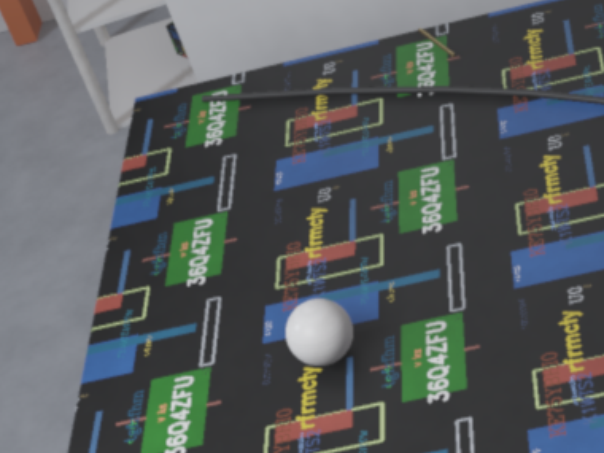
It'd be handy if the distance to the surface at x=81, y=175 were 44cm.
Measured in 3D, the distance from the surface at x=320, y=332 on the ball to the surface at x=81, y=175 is 161.5cm.
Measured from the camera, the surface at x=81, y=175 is 274.6cm away.
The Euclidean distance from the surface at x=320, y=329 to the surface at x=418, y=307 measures 8cm.
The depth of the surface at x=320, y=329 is 117.3cm.
